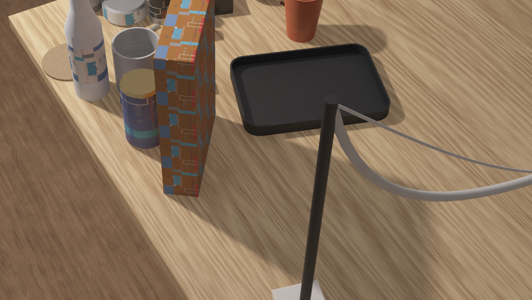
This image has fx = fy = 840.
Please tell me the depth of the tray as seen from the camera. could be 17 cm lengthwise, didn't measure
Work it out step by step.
True span ≈ 25.8 cm
Edges: (235, 98), (380, 79)
Span in the image = √((380 - 235)² + (98 - 79)²) = 146 px
Distance from the camera = focal length · true span / span in the image = 840 · 25.8 / 146 = 148.4 cm
